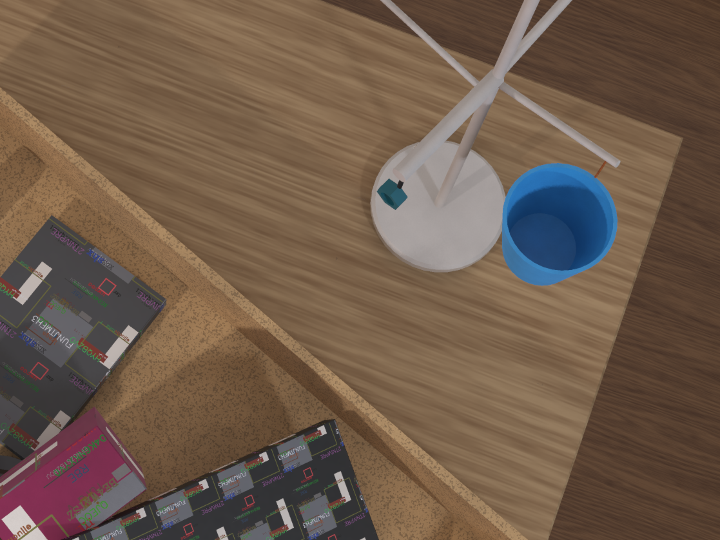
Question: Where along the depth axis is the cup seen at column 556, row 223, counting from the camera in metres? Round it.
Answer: 1.5

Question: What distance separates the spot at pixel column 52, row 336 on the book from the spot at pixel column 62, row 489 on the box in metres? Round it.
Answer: 0.2

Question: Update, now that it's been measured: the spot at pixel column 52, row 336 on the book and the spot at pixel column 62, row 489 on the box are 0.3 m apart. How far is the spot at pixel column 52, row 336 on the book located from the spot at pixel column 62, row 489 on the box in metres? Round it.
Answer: 0.3

